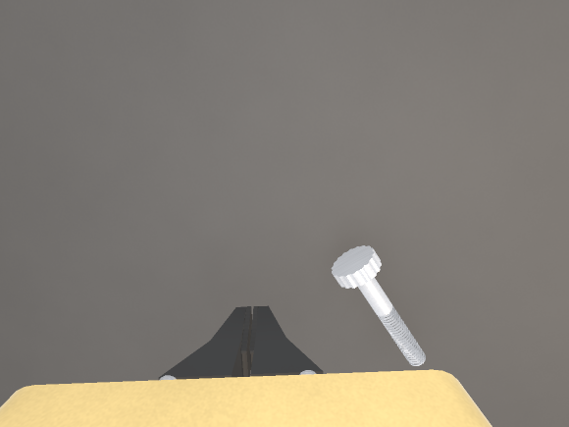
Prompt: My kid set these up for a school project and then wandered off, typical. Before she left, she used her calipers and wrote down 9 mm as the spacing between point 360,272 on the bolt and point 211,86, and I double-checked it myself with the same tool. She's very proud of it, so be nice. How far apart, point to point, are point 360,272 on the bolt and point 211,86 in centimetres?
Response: Roughly 9 centimetres. The 9 mm figure must have the wrong number or unit.

